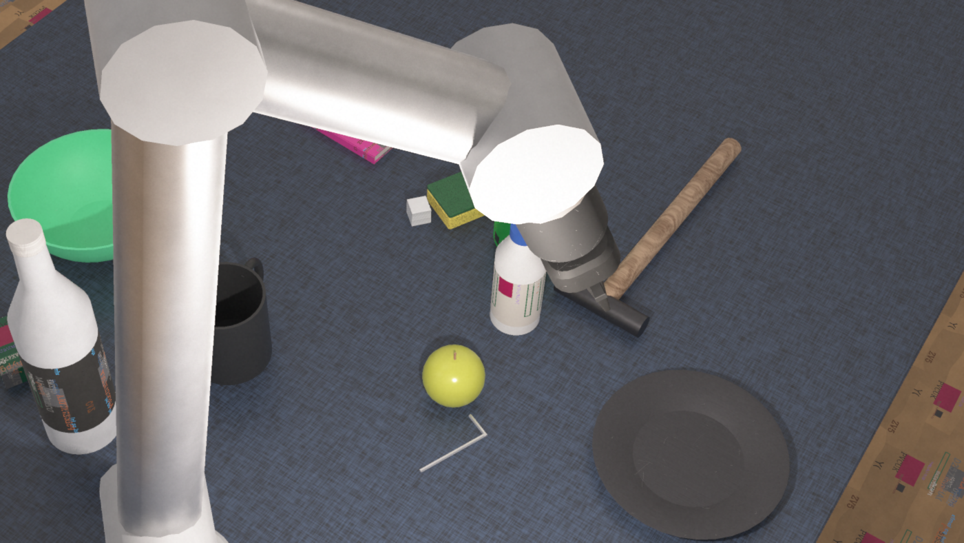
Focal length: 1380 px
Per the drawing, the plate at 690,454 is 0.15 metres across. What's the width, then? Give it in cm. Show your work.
Real size ≈ 15.0 cm (given)
So the width is 15.0 cm.
